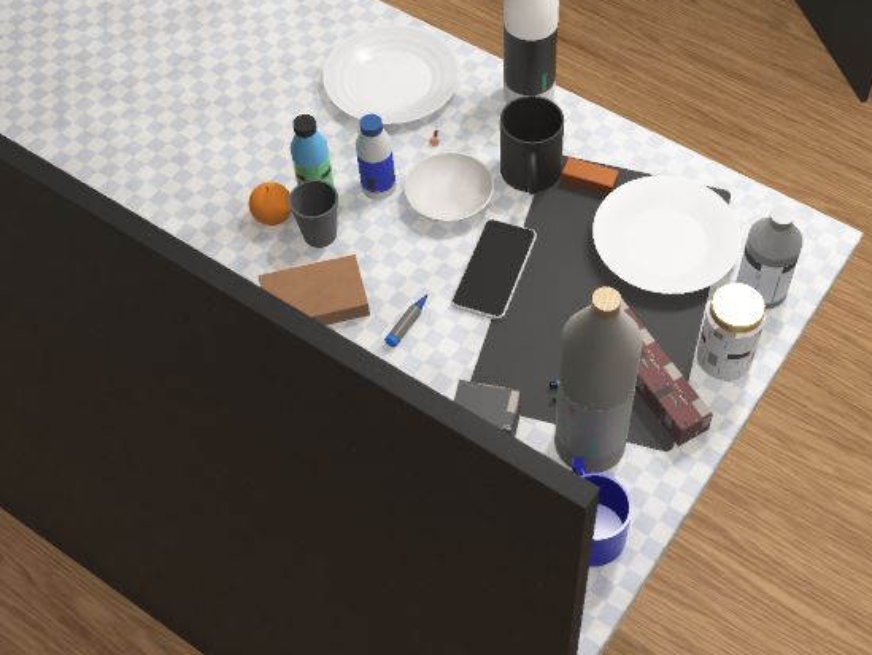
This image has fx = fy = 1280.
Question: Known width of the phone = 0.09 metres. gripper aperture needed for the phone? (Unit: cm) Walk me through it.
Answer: Actual size = 9.0 cm (given)
No estimate is needed, so the answer is 9.0 cm.
